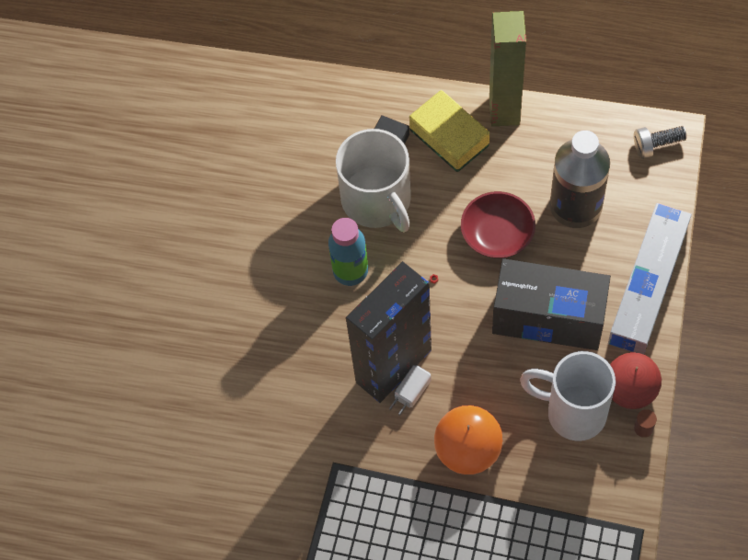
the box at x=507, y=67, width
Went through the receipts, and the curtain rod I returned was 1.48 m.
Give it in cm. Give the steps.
Depth ≈ 183.6 cm
Edge pixels: (491, 68), (524, 69)
Span in pixels = √((524 − 491)² + (69 − 68)²) = 33 px
Focal length ≈ 1540 px
Physical span = depth × span in pixels ÷ focal length = 183.6 × 33 ÷ 1540 = 3.9 cm
